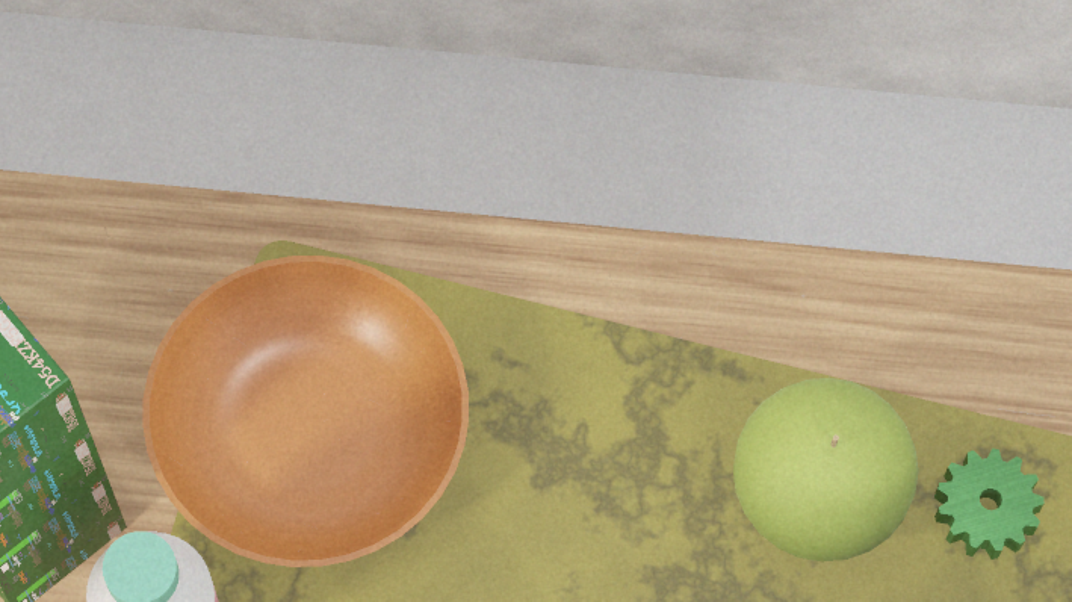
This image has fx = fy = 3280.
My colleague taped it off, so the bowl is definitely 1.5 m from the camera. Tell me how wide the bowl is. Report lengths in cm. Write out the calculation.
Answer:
Distance = 150.0 cm (as stated)
Endpoints: (144, 411), (467, 411)
Size in pixels = 467 - 144 = 323 px
Actual size = distance * size in pixels / focal length = 150.0 * 323 / 3280 = 14.8 cm
